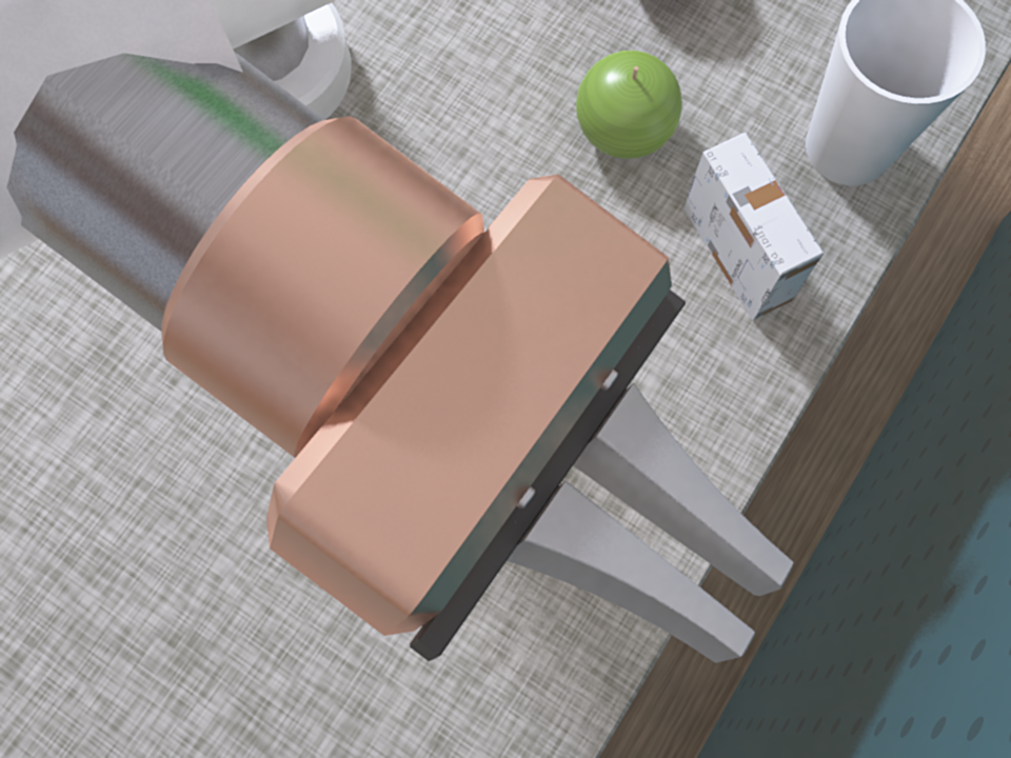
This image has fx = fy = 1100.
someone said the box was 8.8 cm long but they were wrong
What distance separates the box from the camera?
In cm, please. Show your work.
True size: about 9.8 cm
Edge pixels: (705, 152), (793, 295)
Size in the image = sqrt((793 - 705)^2 + (295 - 152)^2) = 168 px
Distance = focal length * true size / size in the image = 1100 * 9.8 / 168 = 64.2 cm
